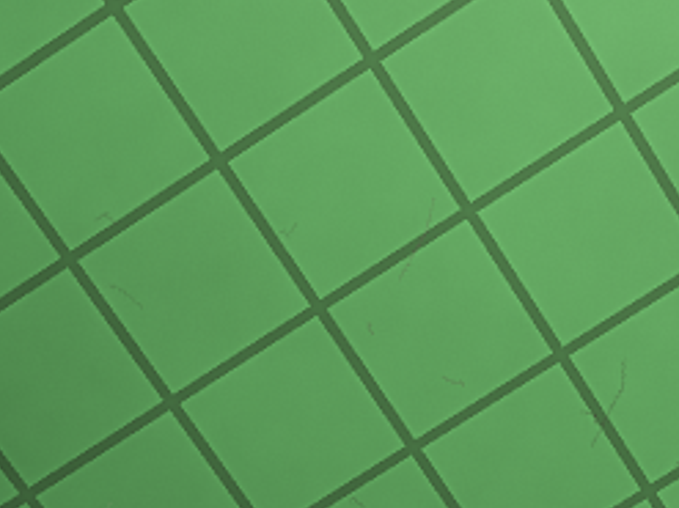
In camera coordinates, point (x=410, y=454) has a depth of 33.3 cm.
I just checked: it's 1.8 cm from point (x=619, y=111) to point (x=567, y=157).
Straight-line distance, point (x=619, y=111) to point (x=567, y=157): 1.8 cm.
